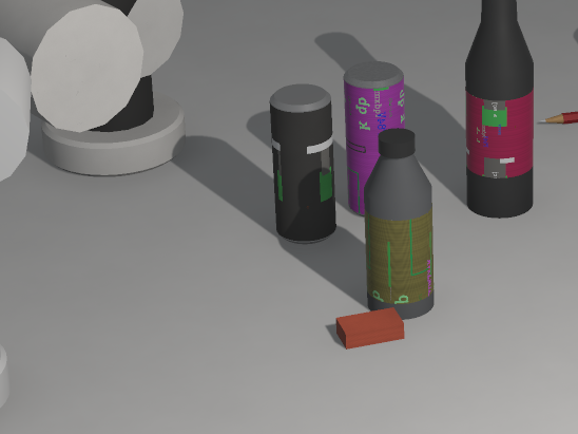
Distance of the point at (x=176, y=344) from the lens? 184 cm
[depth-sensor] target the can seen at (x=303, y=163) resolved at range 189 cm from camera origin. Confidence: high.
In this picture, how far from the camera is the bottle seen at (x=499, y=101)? 191 cm
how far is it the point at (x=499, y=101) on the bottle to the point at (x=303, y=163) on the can 18 cm
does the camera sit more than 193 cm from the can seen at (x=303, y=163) No
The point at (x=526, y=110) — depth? 192 cm
